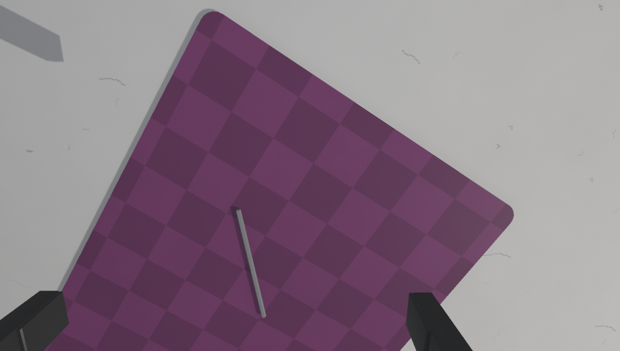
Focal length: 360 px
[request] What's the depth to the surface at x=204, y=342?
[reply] Approximately 9.4 inches.
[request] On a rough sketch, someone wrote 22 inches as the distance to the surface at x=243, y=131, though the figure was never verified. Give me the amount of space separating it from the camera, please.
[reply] Maybe 7.8 inches.
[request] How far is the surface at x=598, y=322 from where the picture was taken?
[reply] Roughly 9.1 inches from the viewpoint.
